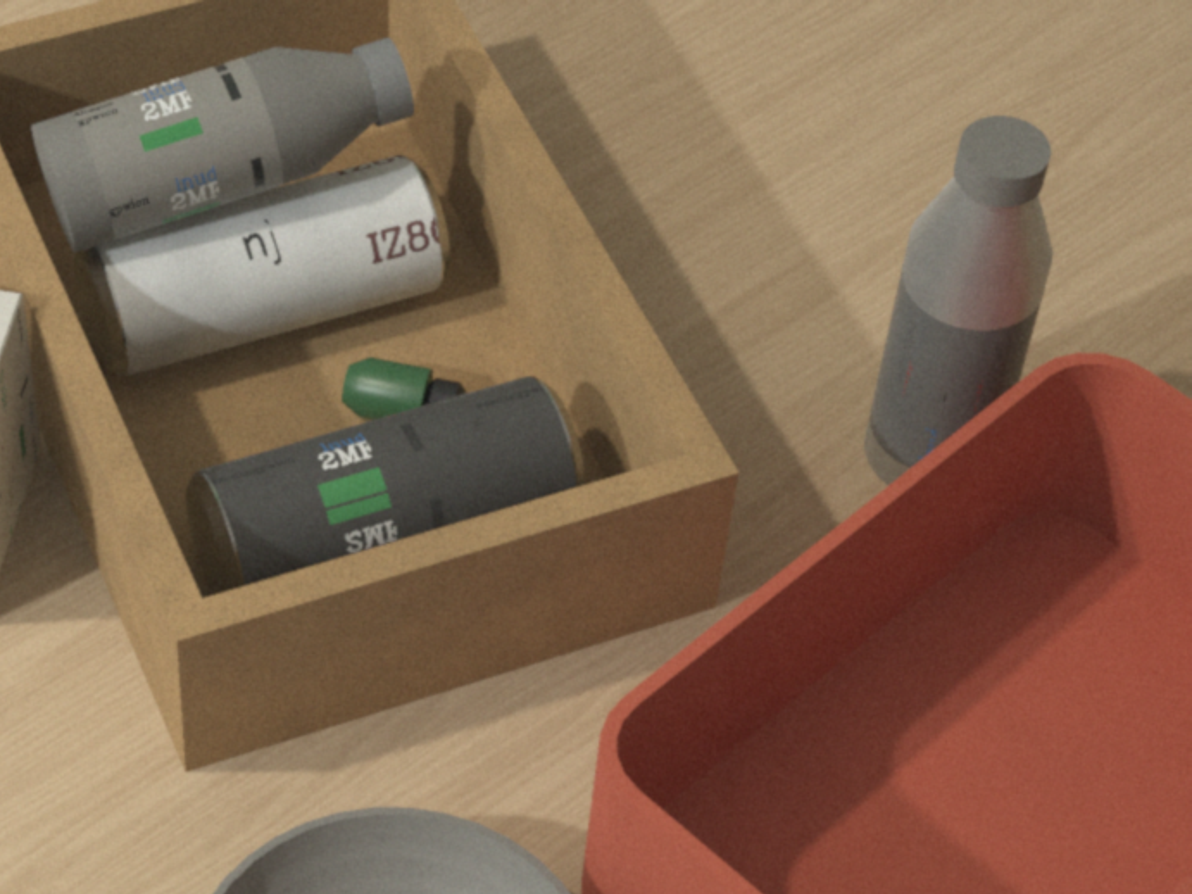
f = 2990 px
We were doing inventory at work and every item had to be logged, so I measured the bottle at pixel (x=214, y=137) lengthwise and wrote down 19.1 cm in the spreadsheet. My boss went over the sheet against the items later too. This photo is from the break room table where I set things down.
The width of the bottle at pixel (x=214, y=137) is 6.5 cm.
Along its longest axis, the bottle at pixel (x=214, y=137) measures 19.1 cm.
